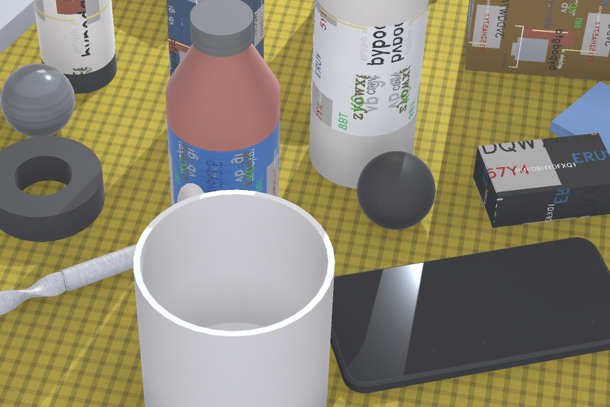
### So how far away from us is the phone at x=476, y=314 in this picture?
~30.2 in

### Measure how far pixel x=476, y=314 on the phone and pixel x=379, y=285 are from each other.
~2.1 in

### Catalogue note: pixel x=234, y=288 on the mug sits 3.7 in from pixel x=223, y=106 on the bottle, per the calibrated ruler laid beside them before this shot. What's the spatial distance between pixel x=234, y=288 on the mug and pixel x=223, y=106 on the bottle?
3.7 in

